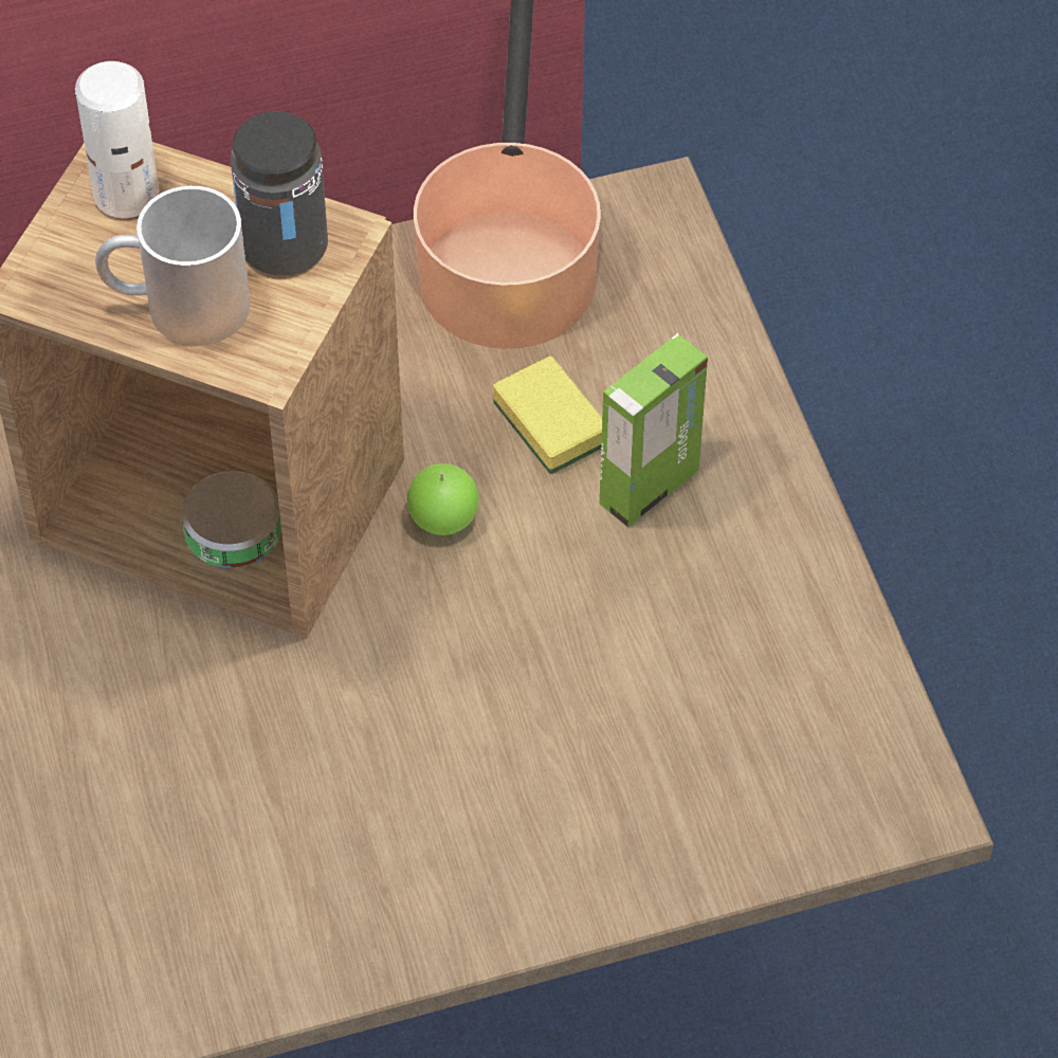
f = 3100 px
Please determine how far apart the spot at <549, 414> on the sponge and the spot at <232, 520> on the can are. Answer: 1 ft.
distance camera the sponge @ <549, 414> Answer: 9.1 ft.
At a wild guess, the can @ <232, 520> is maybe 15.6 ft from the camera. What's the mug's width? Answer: 0.4 ft.
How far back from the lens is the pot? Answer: 9.6 ft.
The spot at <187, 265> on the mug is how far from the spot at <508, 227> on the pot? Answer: 2.1 ft.
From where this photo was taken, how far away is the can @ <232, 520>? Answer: 8.8 ft.
